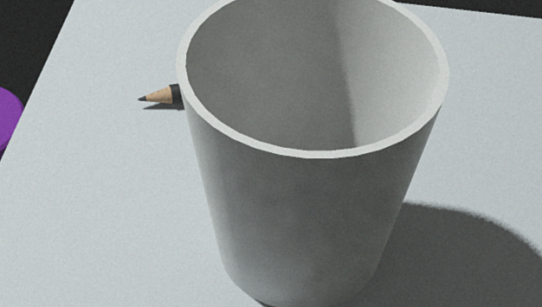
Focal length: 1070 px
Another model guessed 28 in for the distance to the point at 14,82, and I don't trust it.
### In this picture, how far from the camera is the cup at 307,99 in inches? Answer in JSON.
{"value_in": 15.4}

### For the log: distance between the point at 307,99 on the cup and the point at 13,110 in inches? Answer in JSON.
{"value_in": 13.4}

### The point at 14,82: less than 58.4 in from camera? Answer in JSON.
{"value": false}

